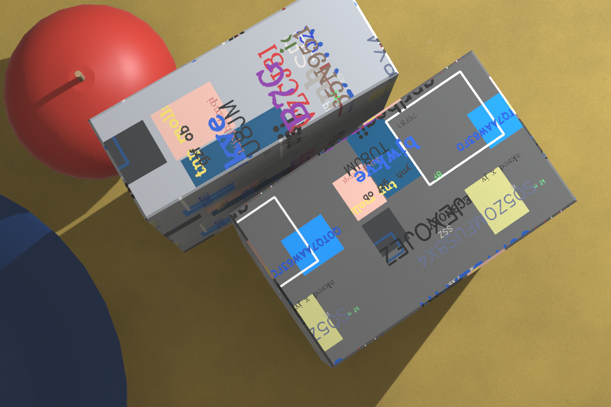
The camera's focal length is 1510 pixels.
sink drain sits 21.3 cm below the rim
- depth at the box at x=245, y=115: 46.8 cm.
